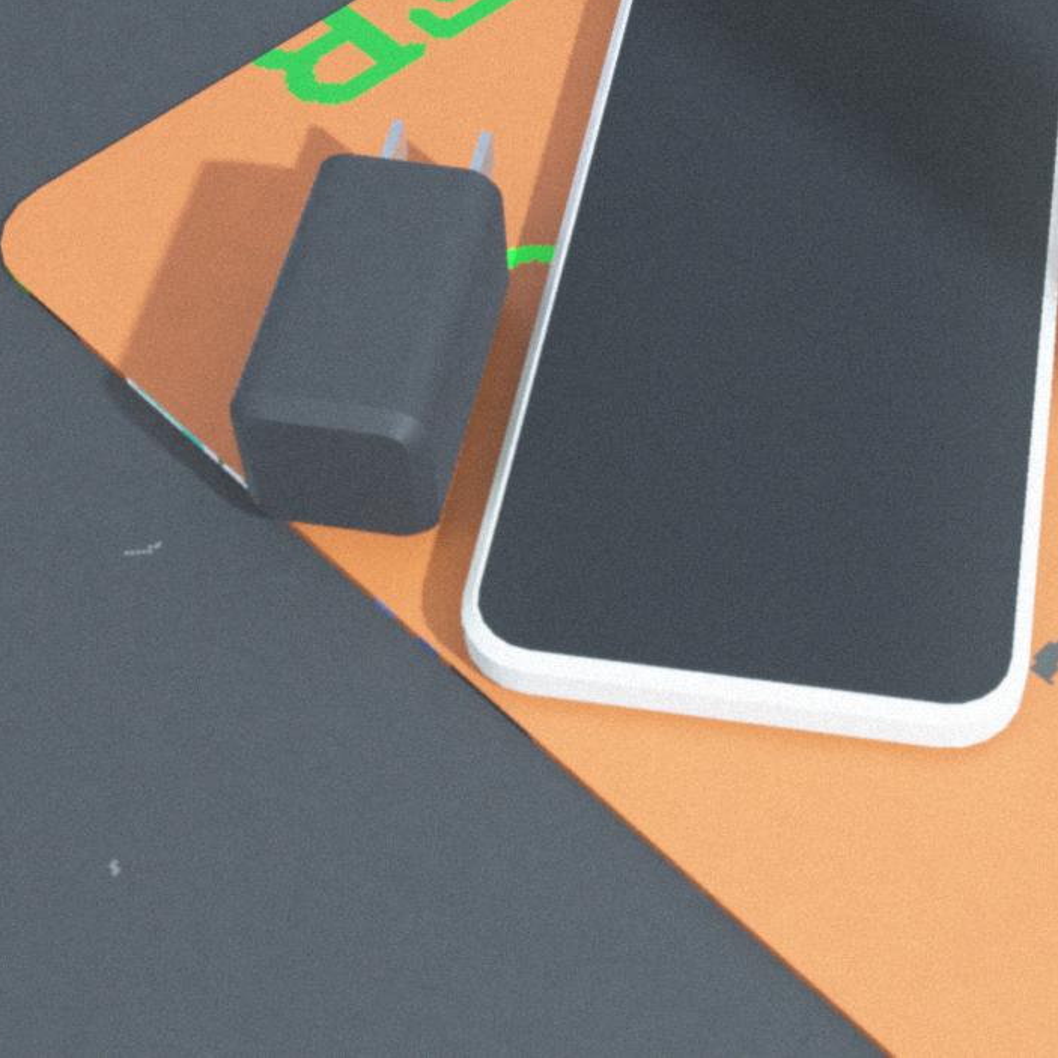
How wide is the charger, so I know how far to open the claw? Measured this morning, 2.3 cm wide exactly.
2.3 cm

